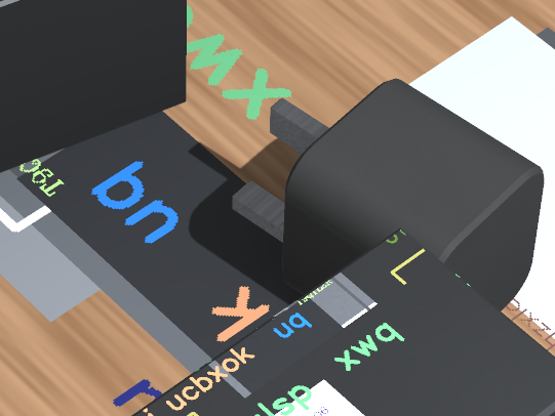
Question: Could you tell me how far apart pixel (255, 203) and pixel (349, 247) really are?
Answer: 3.7 centimeters

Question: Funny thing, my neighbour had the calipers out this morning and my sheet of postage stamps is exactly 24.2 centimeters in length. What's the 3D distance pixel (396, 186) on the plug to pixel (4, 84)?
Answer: 9.4 centimeters

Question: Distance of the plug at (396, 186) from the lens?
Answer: 57.9 centimeters

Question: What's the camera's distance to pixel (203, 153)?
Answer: 64.1 centimeters

